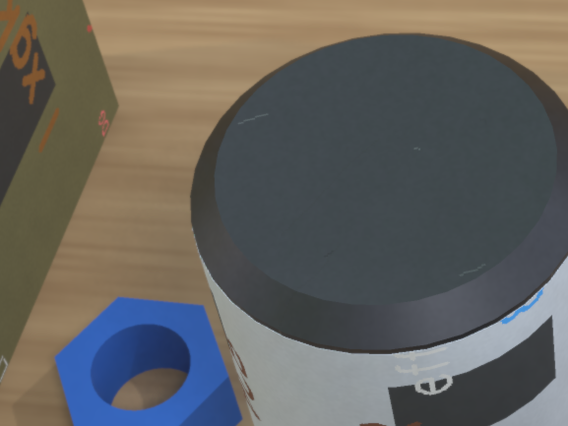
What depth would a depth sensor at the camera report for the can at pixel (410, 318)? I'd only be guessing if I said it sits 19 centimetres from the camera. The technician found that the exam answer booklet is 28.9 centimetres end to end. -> ~22.3 centimetres
